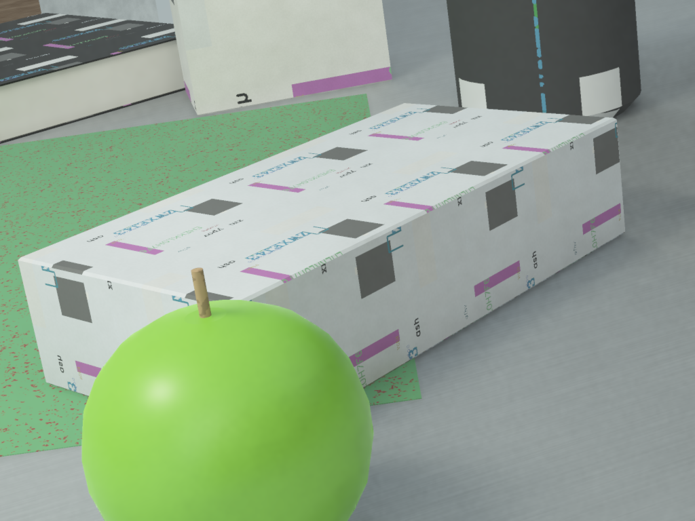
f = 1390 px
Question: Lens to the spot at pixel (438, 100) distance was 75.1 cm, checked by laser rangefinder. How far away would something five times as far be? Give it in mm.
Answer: 3755 mm

